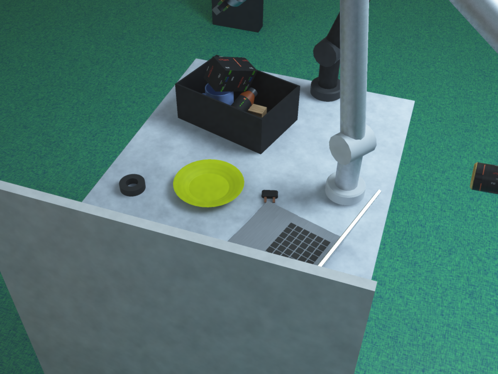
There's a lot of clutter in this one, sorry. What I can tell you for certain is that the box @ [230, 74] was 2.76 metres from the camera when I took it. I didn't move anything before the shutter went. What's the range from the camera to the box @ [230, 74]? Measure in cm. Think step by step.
Depth ≈ 276.0 cm (your figure)
No estimate is needed, so the answer is 276.0 cm.
